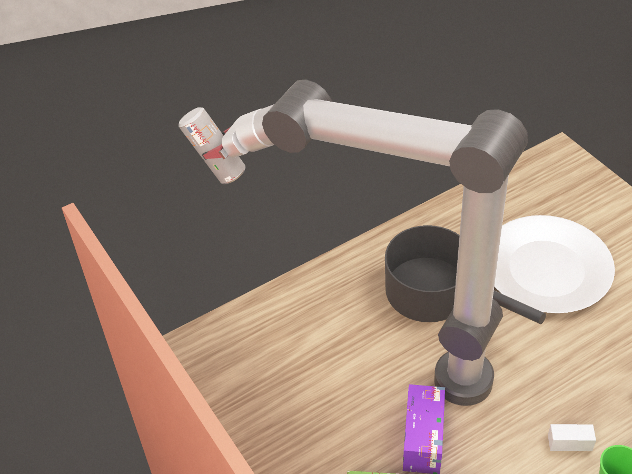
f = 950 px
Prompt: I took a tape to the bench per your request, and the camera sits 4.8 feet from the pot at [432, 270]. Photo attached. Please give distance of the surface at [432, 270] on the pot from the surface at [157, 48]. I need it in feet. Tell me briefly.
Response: Straight line: 4.9 feet.

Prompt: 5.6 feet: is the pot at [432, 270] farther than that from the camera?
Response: No.

